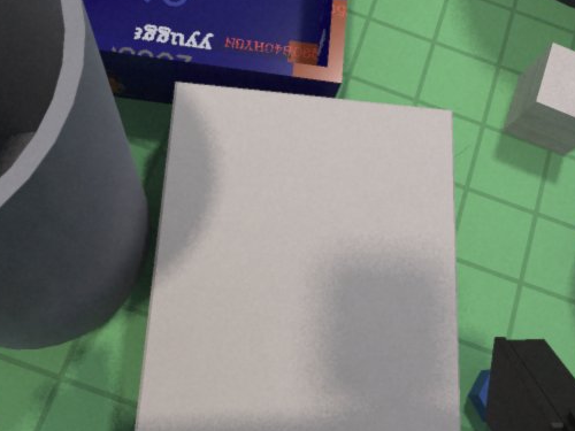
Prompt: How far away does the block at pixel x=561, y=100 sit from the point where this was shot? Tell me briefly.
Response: It's about 20.6 centimetres away.

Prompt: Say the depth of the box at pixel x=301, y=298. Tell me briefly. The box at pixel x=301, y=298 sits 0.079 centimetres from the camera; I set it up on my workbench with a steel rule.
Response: About 17.1 centimetres, going by the photo. Is 0.079 centimetres a typo?

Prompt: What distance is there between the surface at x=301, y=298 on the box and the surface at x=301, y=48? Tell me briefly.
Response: Around 9.9 centimetres, point to point.

